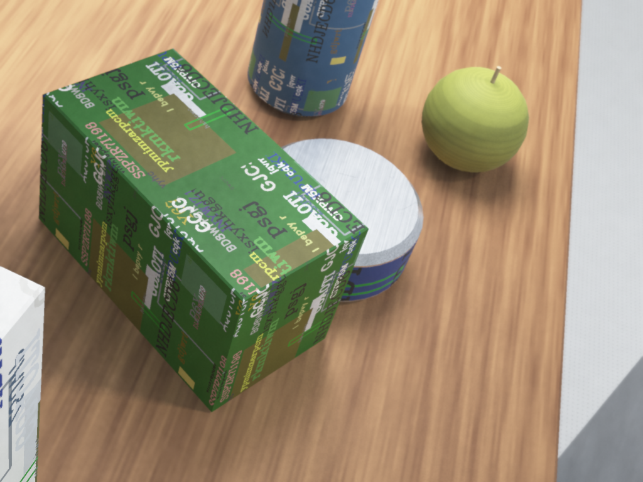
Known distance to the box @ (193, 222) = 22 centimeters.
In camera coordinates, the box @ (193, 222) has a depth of 22 centimeters.
